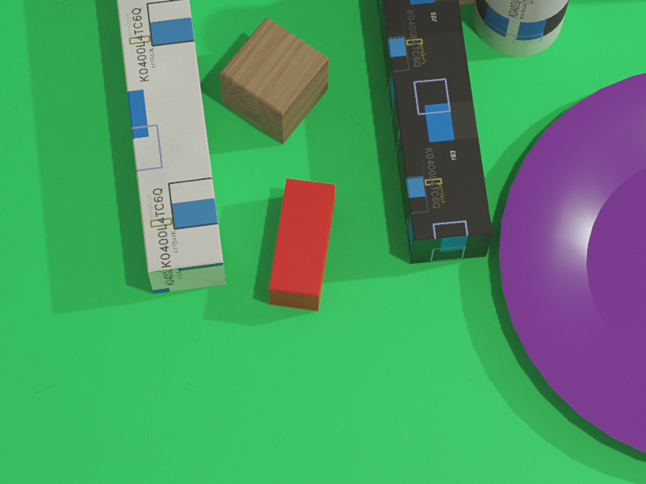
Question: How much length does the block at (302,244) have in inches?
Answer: About 2.7in

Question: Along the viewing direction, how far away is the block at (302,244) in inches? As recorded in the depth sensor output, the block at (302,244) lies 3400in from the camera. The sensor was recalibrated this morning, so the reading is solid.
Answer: I think there's been a mix-up: it looks like 38.3in, not 3400in.

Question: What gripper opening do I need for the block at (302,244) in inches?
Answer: About 1.1in

